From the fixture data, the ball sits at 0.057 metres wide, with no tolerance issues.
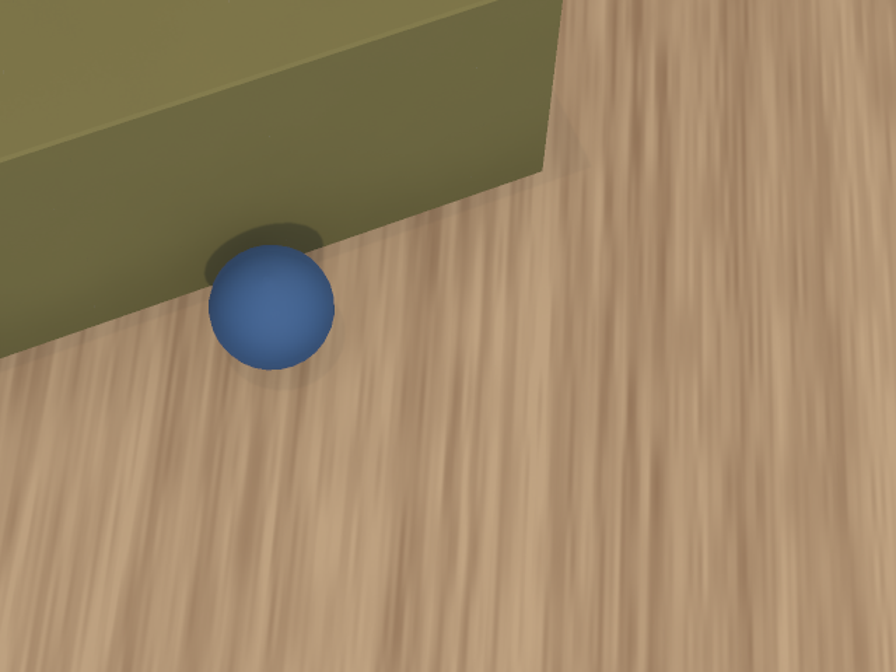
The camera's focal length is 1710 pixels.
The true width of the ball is 0.057 metres.
